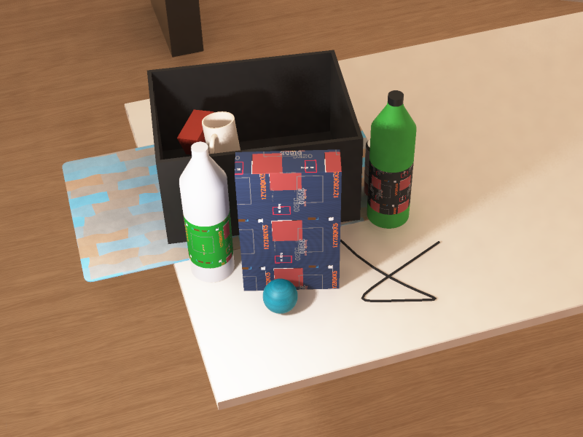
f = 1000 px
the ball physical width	0.07 metres
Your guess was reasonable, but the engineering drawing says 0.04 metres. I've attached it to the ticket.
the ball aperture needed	0.04 metres
